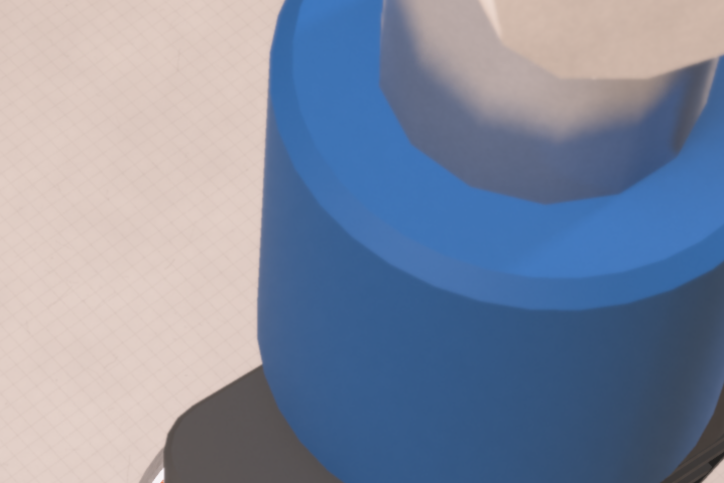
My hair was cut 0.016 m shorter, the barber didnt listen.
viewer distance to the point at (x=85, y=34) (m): 1.962
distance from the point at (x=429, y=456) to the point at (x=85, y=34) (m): 1.59
